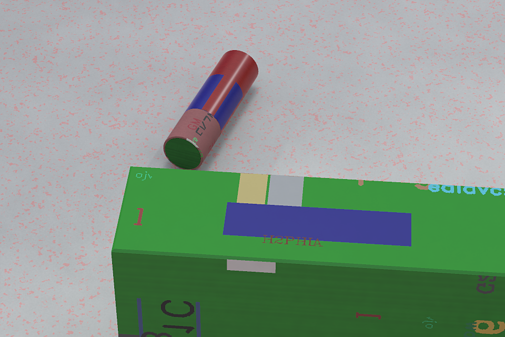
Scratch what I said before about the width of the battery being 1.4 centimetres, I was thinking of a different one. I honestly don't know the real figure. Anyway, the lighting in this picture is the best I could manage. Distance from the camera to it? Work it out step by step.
Real span ≈ 1.8 cm
Edges: (194, 98), (228, 121)
Apparent span = √((228 − 194)² + (121 − 98)²) = 41 px
Focal length ≈ 1430 px
Distance = focal length × real span / apparent span = 1430 × 1.8 / 41 = 62.8 cm
